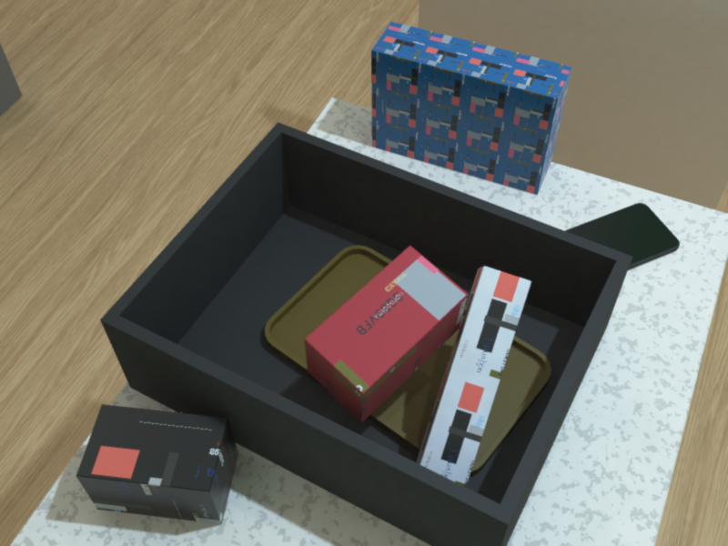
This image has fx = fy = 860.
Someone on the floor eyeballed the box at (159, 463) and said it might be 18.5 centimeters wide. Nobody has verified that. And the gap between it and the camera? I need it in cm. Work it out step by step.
True size ≈ 13.4 cm
Edge pixels: (83, 454), (233, 472)
Size in pixels = √((233 − 83)² + (472 − 454)²) = 151 px
Depth = focal length × true size ÷ size in pixels = 860 × 13.4 ÷ 151 = 76.3 cm
